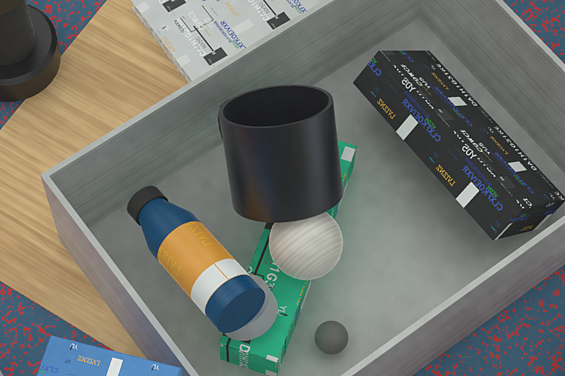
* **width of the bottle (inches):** 1.7
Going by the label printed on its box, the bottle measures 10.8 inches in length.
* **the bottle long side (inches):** 10.8
